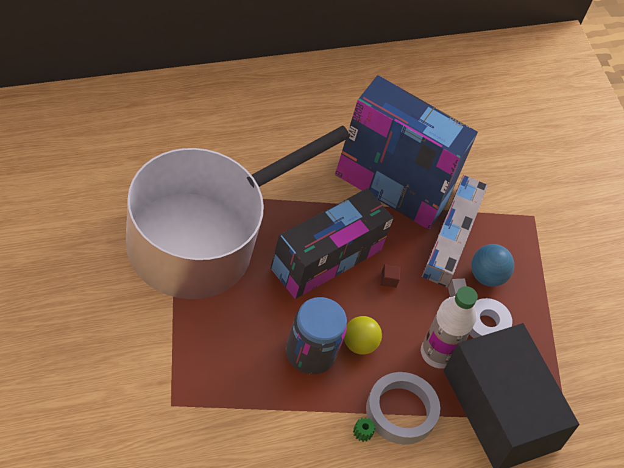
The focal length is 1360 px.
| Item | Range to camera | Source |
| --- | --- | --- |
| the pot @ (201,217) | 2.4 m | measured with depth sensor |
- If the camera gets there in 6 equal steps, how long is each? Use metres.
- 0.4 m
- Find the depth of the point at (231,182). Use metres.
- around 2.4 m
